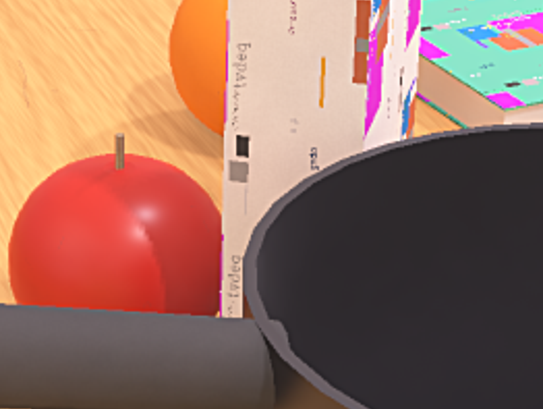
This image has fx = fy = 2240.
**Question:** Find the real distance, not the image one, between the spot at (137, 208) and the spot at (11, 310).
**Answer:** 0.157 metres.

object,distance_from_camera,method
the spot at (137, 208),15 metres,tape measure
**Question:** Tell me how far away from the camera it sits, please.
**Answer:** About 0.614 metres, going by the photo. Is 15 metres a typo?

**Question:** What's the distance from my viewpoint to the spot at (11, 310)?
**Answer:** 0.459 metres.

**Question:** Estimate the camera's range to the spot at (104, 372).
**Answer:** 0.459 metres.

